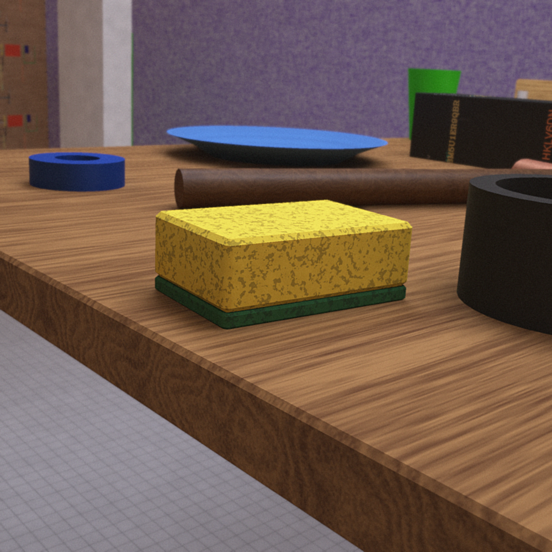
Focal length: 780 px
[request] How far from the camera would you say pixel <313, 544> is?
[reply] Around 143.9 cm
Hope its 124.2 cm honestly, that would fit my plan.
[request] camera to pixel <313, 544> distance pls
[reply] Around 143.9 cm
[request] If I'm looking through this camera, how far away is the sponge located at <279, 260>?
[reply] Around 27.8 cm
